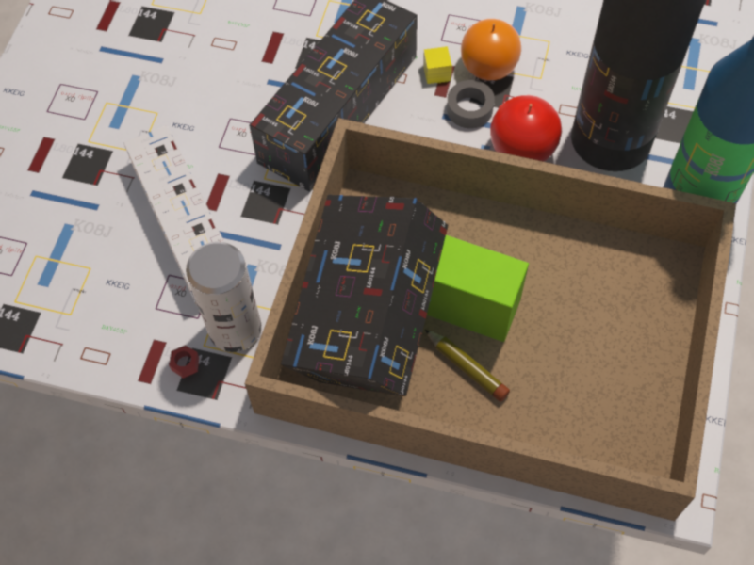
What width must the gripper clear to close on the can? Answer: Around 5 cm across.
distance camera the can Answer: The depth is 94 cm.
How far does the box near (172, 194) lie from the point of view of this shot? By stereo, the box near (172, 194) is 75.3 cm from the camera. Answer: The depth is 75.3 cm.
